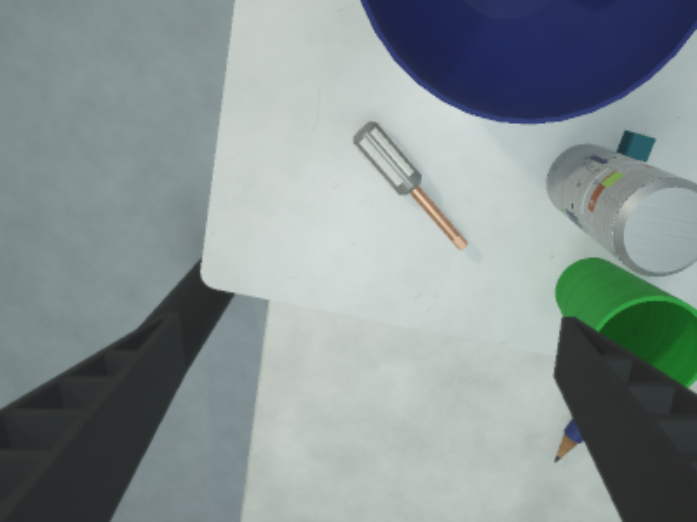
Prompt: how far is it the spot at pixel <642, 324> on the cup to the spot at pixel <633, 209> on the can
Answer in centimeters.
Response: 15.5 cm.

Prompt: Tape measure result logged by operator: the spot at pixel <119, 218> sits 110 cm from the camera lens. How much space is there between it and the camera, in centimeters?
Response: 110 cm.

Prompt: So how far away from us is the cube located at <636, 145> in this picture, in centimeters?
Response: 37.3 cm.

